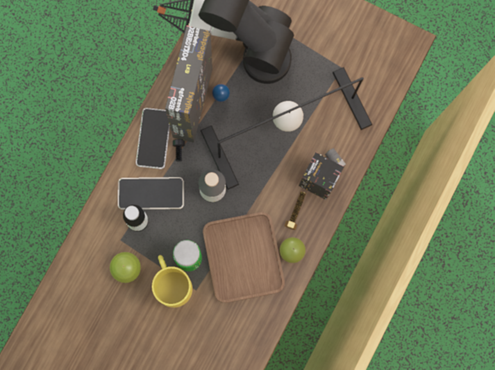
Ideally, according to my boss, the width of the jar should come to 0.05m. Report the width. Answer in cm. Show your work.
Depth: about 211.6 cm
Edges: (175, 261), (199, 249)
Apparent size = sqrt((199 - 175)^2 + (261 - 249)^2) = 27 px
Focal length: about 950 px
True size = depth * apparent size / focal length = 211.6 * 27 / 950 = 6.0 cm
